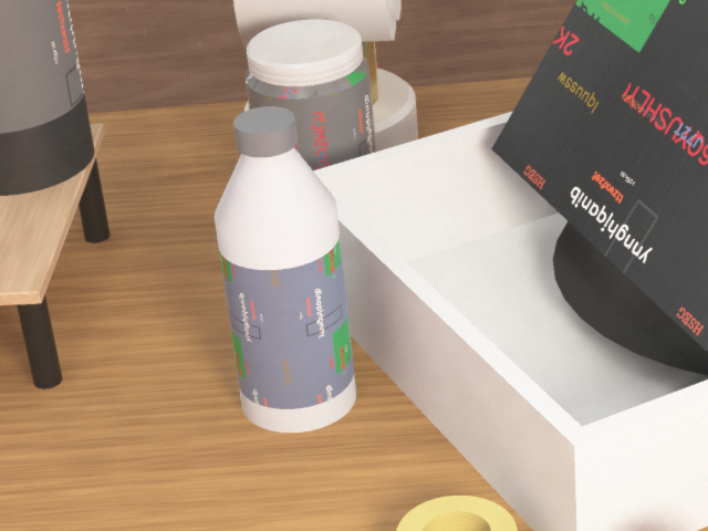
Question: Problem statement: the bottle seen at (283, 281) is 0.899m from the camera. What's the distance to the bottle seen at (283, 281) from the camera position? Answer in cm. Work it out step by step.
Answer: Distance from the camera = 89.9 cm (as stated)
So the depth is 89.9 cm.
